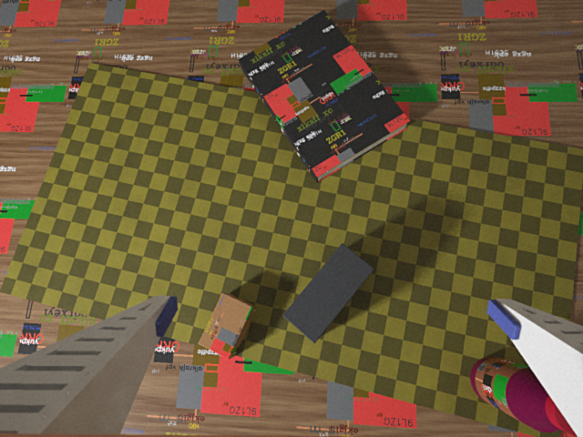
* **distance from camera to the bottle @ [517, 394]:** 33.1 cm.
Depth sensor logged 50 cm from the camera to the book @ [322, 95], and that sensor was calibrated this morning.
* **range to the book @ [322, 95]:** 50 cm.
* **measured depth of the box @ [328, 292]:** 40.1 cm.
